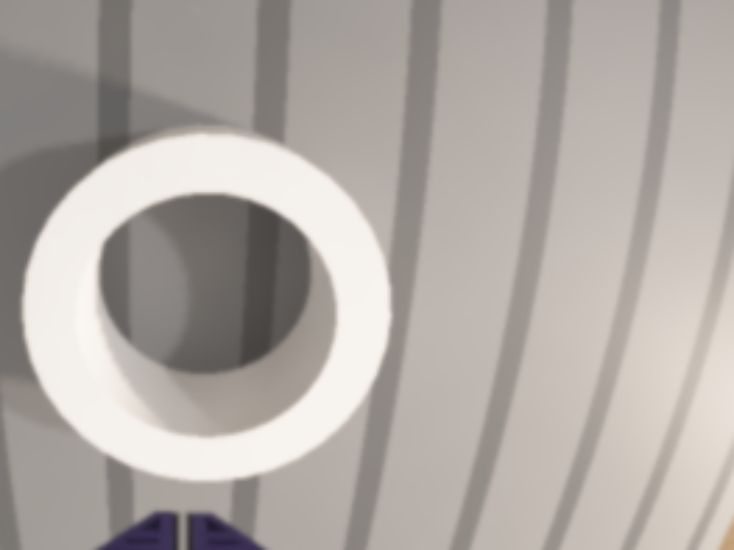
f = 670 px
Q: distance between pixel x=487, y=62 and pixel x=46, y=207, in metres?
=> about 0.163 meters
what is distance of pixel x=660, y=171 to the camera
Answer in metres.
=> about 0.264 meters
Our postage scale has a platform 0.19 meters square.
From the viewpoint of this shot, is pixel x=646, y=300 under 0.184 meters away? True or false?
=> false
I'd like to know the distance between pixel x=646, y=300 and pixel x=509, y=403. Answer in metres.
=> about 0.076 meters
